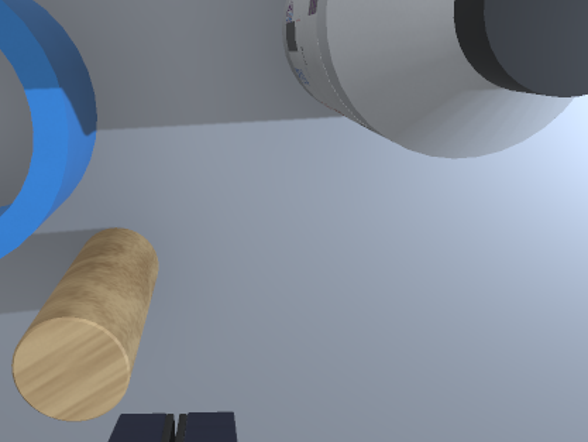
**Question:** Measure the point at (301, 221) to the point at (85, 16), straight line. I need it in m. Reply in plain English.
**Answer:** Straight line: 0.112 metres.

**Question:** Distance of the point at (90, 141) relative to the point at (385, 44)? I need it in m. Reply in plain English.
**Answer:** Straight line: 0.135 metres.

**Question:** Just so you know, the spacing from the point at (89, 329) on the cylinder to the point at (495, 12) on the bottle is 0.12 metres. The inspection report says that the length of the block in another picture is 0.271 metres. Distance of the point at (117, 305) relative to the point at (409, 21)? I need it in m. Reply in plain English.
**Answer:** 0.111 metres

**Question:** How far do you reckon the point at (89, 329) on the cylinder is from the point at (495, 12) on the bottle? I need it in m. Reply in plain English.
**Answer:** That's given as 0.12 metres.

